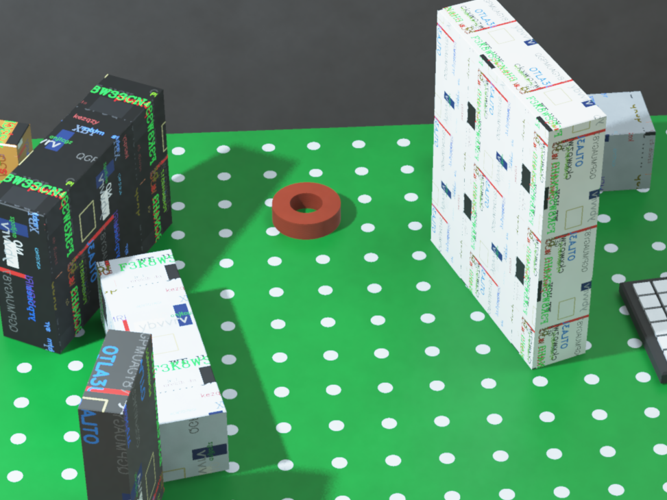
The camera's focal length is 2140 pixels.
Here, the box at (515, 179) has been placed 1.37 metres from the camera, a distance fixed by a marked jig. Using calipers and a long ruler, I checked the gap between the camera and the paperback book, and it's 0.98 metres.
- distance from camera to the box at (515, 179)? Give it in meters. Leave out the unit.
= 1.37
